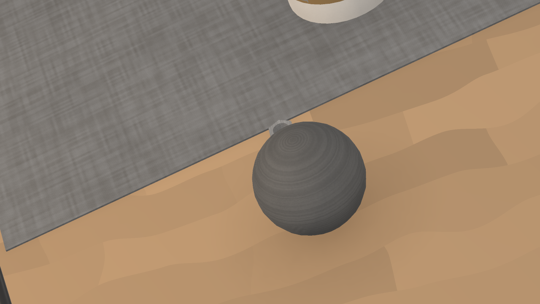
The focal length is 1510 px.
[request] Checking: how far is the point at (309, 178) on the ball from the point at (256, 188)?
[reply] ~3.2 centimetres
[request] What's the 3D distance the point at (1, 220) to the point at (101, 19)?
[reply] ~16.2 centimetres
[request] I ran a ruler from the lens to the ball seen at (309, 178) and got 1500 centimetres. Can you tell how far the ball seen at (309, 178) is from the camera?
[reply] Roughly 72.5 centimetres. The 1500 centimetres figure must have the wrong number or unit.
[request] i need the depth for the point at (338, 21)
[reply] ~87.1 centimetres
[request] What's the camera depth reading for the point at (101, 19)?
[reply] ~94.1 centimetres
